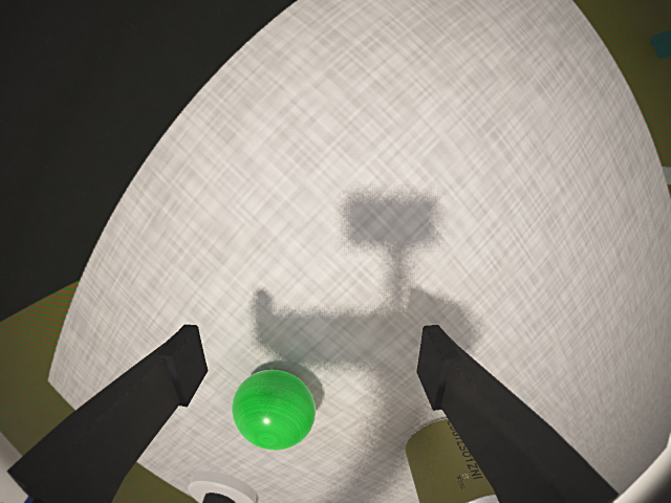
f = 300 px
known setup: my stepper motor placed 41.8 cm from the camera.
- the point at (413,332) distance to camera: 23.2 cm
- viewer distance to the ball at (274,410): 17.9 cm
